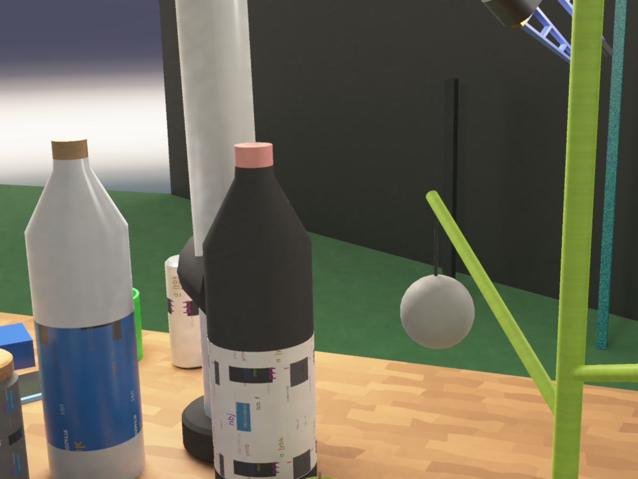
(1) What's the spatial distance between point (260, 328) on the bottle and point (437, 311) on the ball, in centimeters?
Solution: about 18 cm
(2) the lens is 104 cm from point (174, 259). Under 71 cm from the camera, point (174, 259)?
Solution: nope
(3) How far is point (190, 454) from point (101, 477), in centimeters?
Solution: about 10 cm
